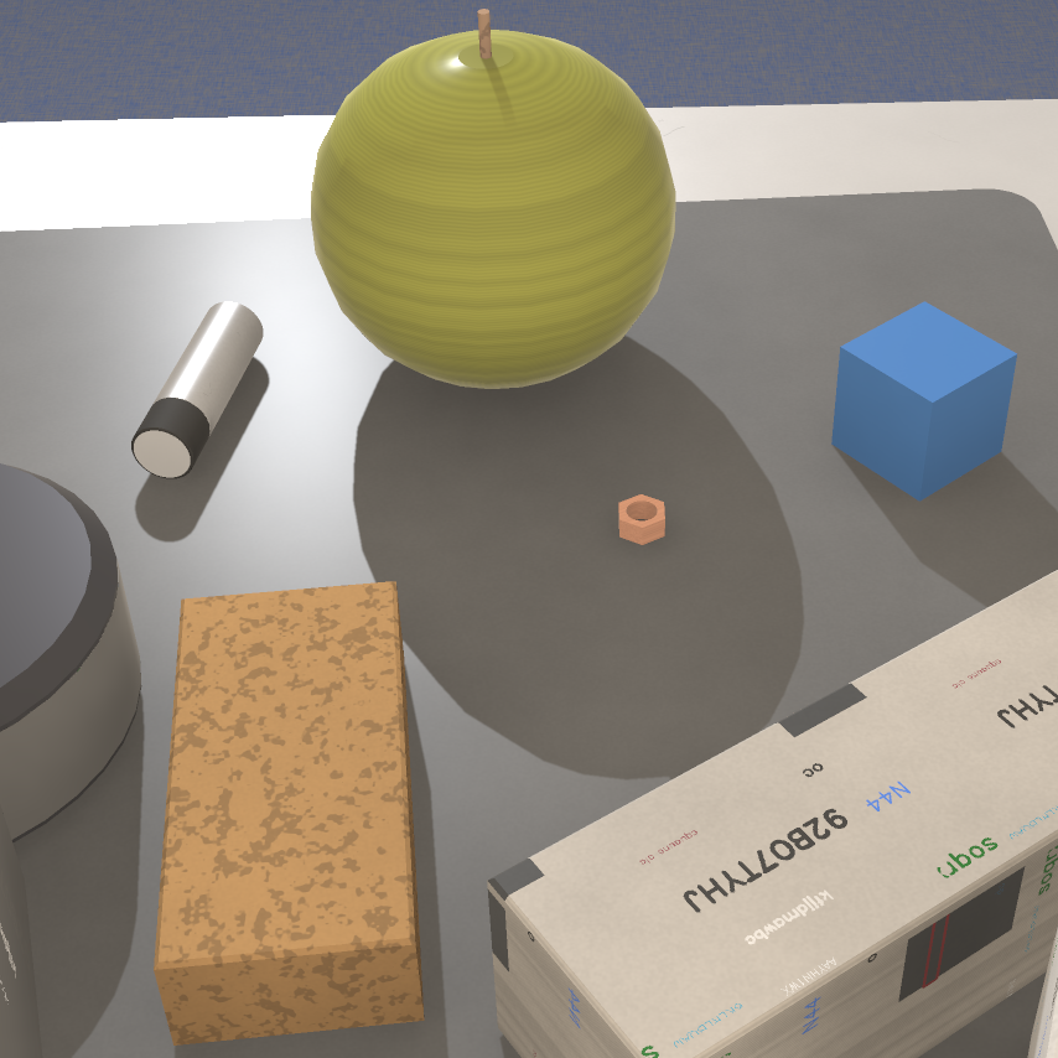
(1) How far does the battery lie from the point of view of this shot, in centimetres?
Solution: Around 42.3 cm.
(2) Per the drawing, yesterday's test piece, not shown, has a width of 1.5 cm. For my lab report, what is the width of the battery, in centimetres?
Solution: Around 1.4 cm.
